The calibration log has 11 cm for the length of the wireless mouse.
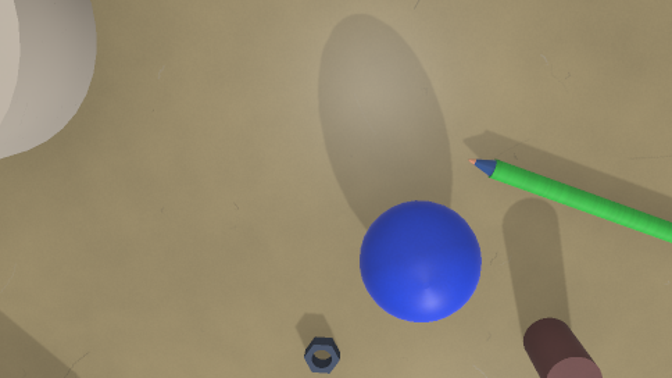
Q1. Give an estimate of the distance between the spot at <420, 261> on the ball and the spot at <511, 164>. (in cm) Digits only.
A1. 5.9

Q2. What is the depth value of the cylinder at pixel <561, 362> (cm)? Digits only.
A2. 20

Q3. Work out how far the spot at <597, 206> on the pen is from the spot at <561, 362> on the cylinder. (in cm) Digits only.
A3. 5.9

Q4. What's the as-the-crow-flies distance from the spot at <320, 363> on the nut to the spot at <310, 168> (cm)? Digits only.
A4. 8.2

